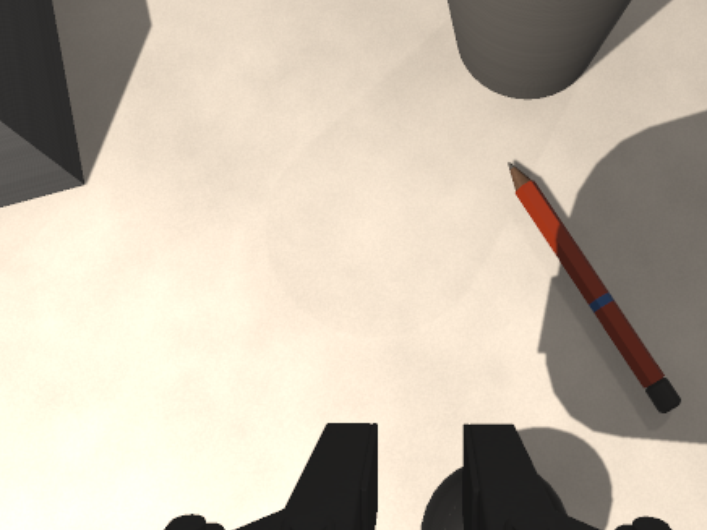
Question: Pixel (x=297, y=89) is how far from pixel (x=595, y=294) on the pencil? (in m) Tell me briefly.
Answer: Straight line: 0.12 m.

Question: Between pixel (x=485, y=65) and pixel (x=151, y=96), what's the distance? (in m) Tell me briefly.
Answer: Around 0.114 m.

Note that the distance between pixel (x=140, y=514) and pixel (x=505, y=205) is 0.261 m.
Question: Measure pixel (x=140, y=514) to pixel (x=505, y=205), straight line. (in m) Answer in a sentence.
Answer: You said it's 0.261 m.

